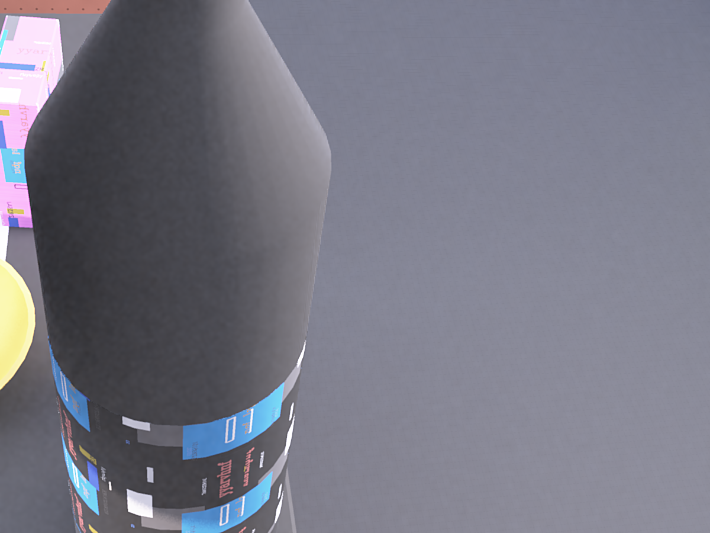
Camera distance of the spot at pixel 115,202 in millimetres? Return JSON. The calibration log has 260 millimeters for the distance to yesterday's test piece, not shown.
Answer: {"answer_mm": 280}
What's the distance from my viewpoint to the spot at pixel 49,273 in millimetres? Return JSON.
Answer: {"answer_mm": 314}
